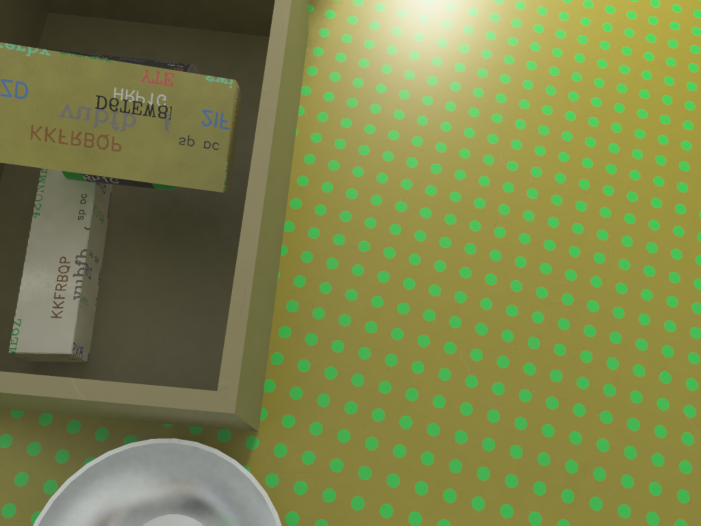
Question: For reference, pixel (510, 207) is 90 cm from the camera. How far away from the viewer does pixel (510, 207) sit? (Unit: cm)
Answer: 90 cm

